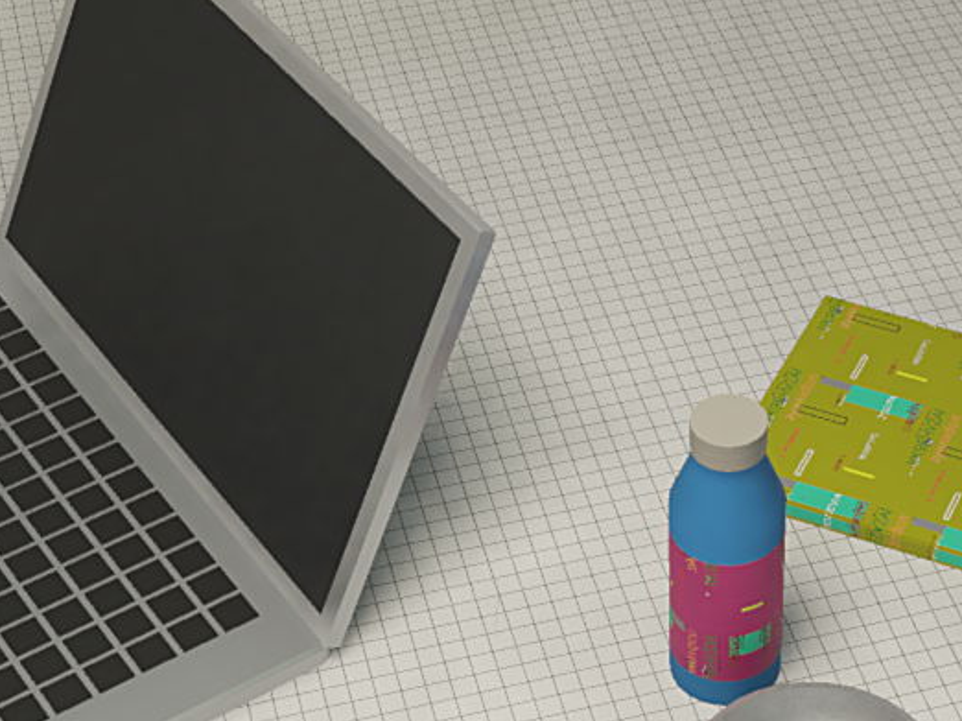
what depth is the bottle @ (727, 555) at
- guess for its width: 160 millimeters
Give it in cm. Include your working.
Real size ≈ 4.5 cm
Opposite edges: (669, 550), (784, 550)
Size in the image = 784 - 669 = 115 px
Focal length ≈ 2640 px
Depth = focal length × real size / size in the image = 2640 × 4.5 / 115 = 103.3 cm
